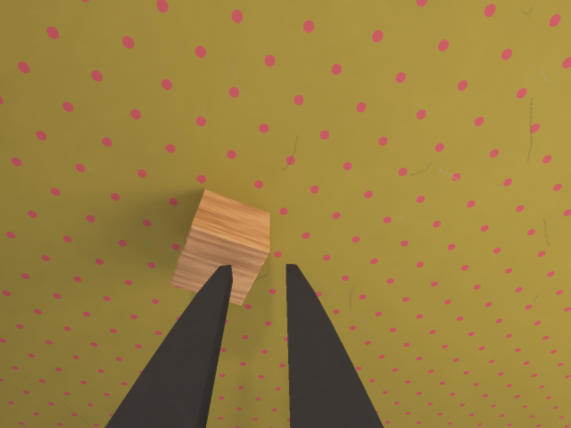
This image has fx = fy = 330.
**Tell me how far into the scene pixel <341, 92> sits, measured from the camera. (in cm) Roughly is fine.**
The camera is 16 cm from pixel <341, 92>.

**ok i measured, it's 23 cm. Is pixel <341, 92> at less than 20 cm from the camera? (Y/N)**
N

